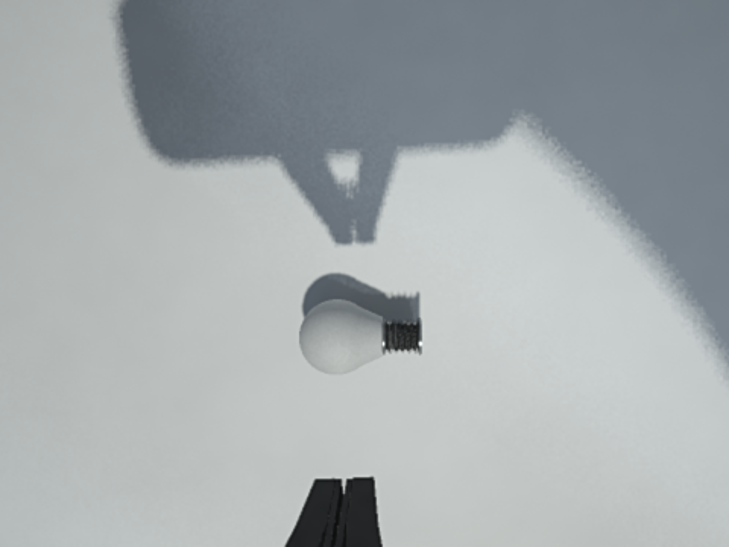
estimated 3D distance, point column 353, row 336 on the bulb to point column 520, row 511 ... 5.5 inches
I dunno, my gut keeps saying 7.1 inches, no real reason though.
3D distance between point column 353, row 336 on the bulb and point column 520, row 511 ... 5.5 inches
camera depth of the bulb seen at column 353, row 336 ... 9.5 inches
